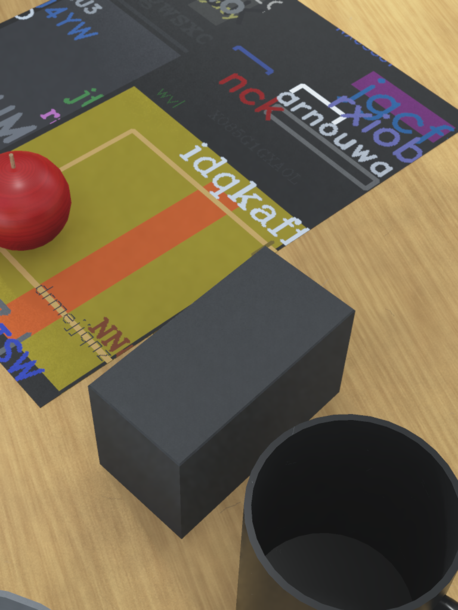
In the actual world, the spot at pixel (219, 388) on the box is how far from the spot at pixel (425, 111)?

336 mm

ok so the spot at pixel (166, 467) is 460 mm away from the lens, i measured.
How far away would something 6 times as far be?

2760 mm

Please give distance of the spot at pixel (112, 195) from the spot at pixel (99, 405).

209 mm

